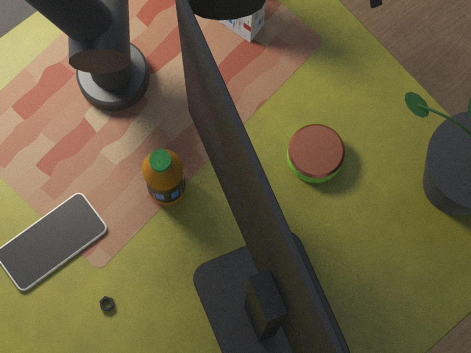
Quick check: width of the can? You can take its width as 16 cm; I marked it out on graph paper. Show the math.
Physical span = 16.0 cm (as stated)
So the width is 16.0 cm.
